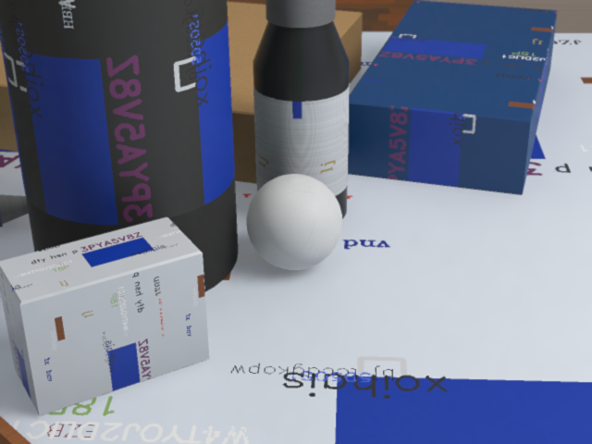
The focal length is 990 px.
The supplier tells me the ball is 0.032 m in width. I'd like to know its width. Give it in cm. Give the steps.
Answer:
Actual size ≈ 3.2 cm (as stated)
Answer: 3.2 cm
